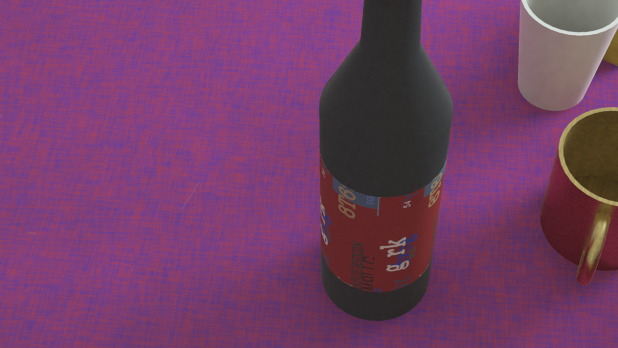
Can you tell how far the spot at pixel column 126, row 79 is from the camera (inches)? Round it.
about 35 inches
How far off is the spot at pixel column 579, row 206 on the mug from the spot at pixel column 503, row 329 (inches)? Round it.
about 4 inches
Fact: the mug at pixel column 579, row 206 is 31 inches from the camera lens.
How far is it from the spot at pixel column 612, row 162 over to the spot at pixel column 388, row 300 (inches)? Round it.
about 8 inches
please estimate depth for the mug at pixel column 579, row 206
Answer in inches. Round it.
31 inches
